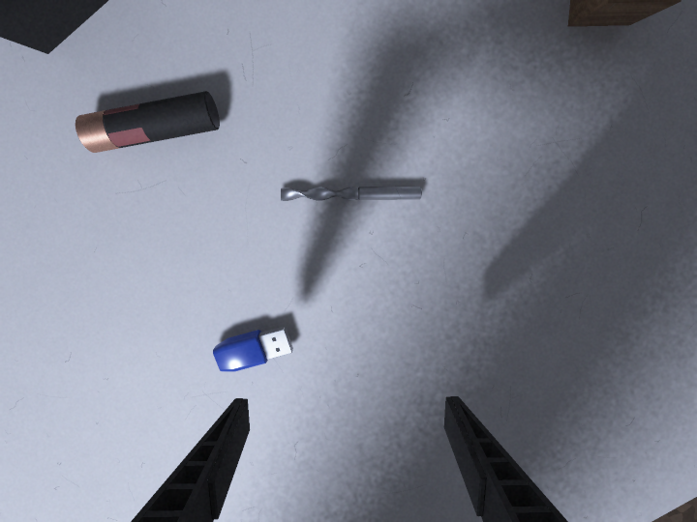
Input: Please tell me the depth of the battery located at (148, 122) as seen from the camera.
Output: Measured from the camera, the battery located at (148, 122) is 5.9 in away.
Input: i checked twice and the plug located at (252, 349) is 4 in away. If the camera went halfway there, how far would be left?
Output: Going by the figure you gave, it's 2 in.
